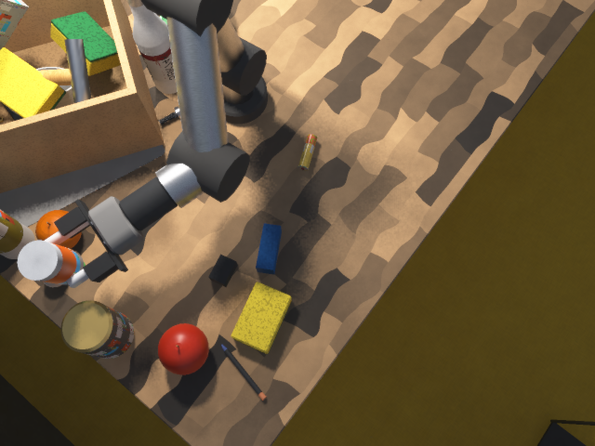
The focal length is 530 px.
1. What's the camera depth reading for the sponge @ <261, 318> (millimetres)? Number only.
837
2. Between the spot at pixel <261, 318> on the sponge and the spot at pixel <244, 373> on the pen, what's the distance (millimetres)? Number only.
89
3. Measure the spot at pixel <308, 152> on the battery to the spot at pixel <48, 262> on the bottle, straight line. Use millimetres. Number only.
459
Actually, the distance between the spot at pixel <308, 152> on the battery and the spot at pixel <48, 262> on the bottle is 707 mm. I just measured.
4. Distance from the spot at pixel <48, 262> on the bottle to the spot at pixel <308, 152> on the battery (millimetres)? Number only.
707
